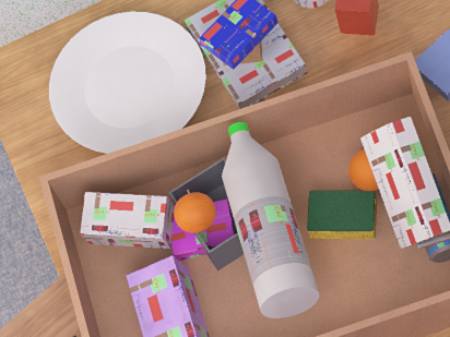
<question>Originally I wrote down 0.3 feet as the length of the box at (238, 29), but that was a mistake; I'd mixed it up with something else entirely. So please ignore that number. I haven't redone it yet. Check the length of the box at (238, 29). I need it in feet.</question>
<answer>approximately 0.4 feet</answer>
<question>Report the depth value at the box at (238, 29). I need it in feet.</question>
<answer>approximately 10 feet</answer>
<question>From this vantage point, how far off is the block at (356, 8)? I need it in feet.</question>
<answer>approximately 10 feet</answer>
